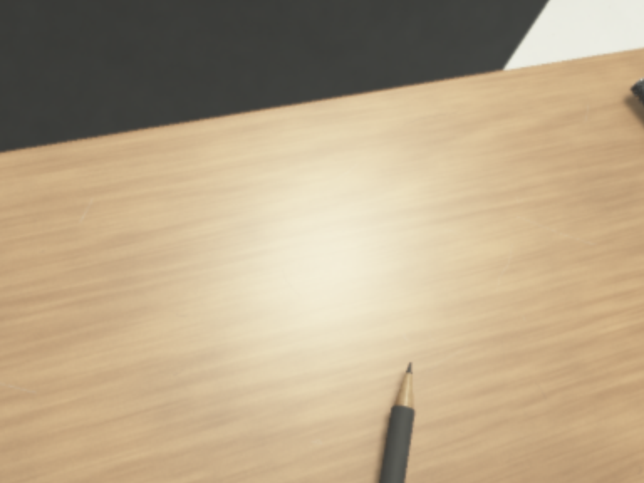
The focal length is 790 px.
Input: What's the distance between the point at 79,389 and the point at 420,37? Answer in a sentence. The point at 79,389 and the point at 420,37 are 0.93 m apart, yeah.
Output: In the real scene, the point at 79,389 and the point at 420,37 are separated by 0.93 m, point to point.
